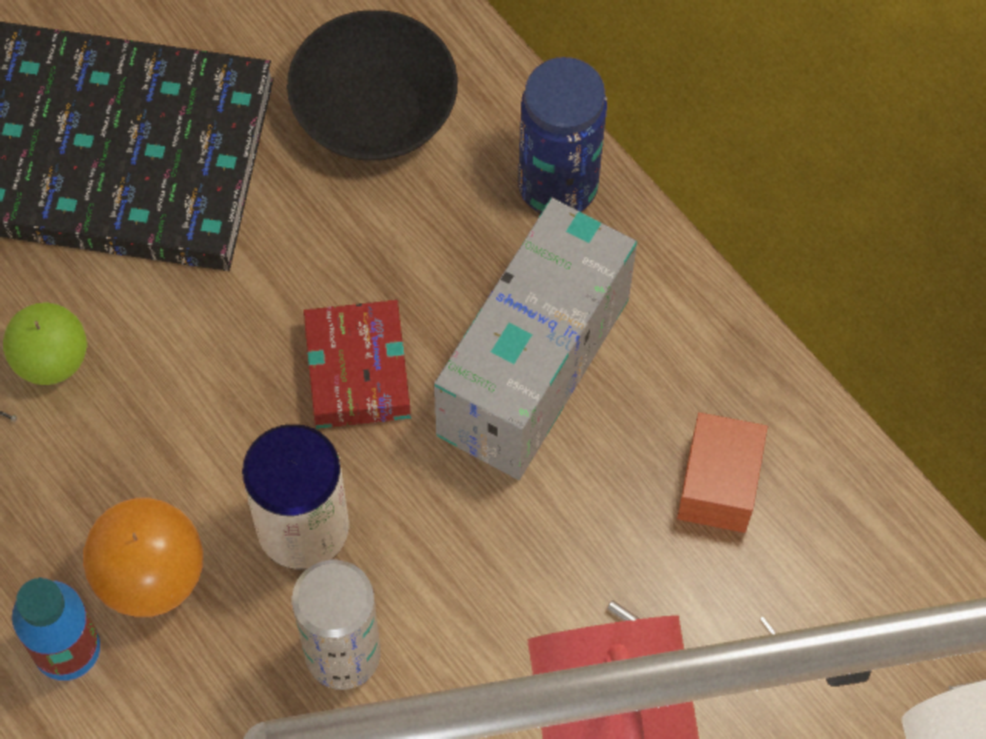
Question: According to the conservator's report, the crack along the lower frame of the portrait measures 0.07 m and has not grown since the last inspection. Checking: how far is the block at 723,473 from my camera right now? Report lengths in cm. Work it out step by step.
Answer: Actual span: about 7.7 cm
Edge pixels: (713, 525), (733, 419)
Span in the image = sqrt((733 - 713)^2 + (525 - 419)^2) = 108 px
Focal length: about 2330 px
Depth = focal length * actual span / span in the image = 2330 * 7.7 / 108 = 166.1 cm
